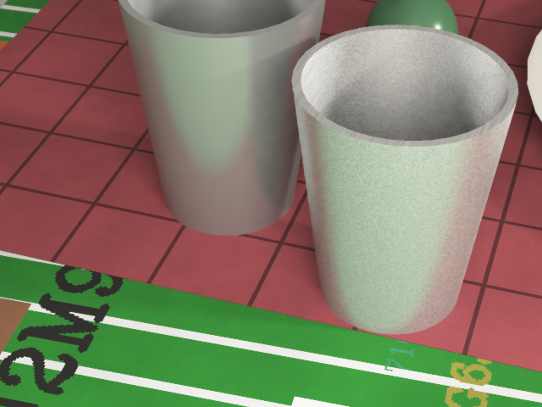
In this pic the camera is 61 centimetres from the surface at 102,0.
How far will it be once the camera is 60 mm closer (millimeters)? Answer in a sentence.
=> That comes to 550 mm.
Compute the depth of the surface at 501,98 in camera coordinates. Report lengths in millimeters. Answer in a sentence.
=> Measured from the camera, the surface at 501,98 is 386 mm away.
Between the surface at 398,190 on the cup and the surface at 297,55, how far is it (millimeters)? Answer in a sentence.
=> A straight line from the surface at 398,190 on the cup to the surface at 297,55 would be 73 mm long.
